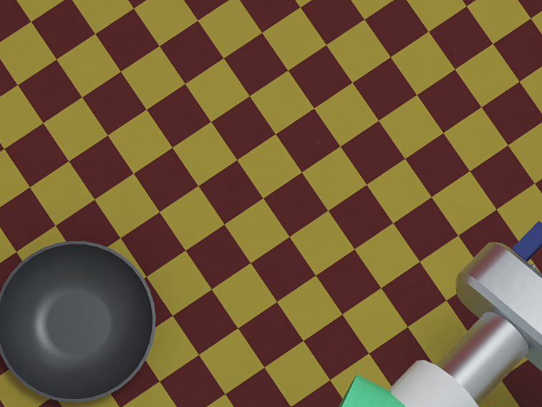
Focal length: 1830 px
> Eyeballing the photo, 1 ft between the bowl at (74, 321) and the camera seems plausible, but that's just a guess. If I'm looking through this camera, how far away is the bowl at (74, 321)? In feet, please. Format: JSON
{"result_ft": 5.9}
